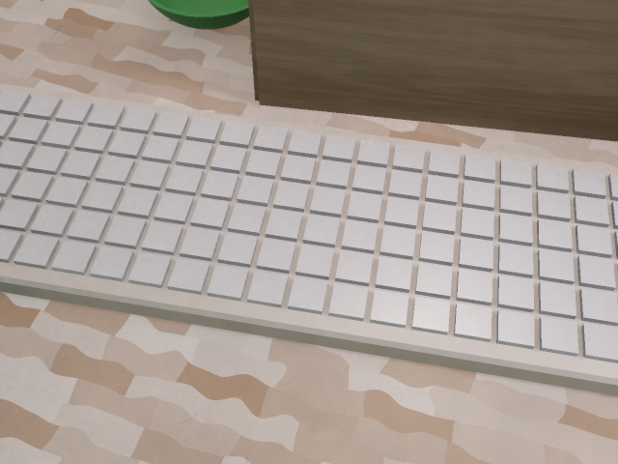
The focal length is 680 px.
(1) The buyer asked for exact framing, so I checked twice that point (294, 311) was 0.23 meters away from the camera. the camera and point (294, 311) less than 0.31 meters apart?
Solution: Yes.
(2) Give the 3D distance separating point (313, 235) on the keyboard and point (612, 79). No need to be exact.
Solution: ~0.13 meters.
